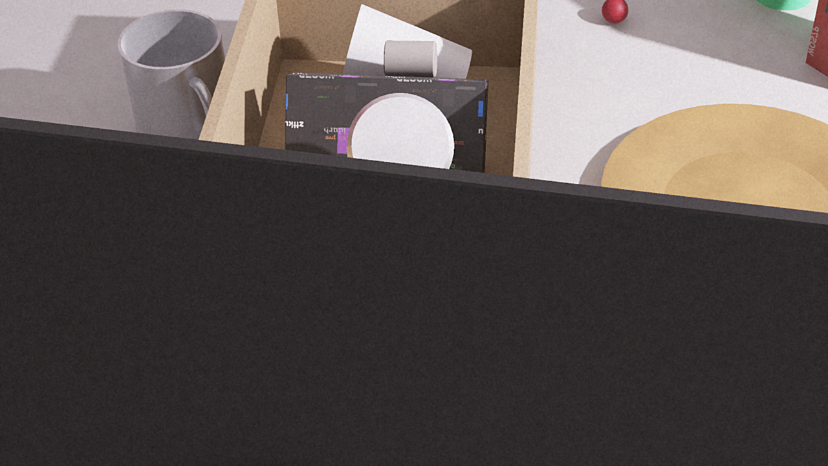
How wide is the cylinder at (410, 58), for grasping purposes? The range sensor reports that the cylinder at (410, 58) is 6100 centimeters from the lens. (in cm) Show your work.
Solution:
6100 centimeters can't be right, so I'll go by the picture.
Distance from the camera ≈ 119.4 cm
Endpoints: (410, 41), (410, 76)
Apparent span = 76 − 41 = 35 px
Focal length ≈ 1380 px
True span = distance from the camera × apparent span ÷ focal length = 119.4 × 35 ÷ 1380 = 3.0 cm
